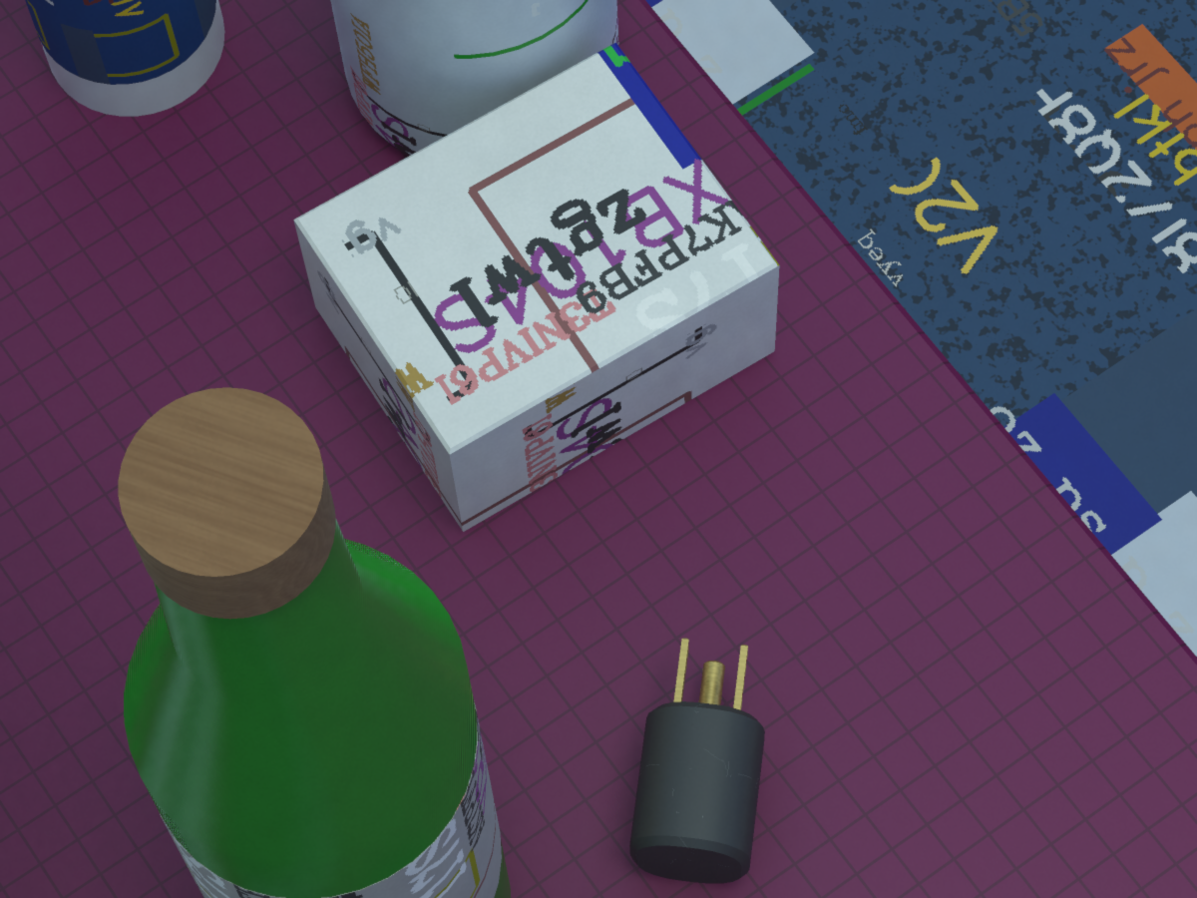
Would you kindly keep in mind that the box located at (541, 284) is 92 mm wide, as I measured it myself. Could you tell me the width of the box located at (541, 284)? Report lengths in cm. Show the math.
Physical span ≈ 9.2 cm (as stated)
Answer: 9.2 cm
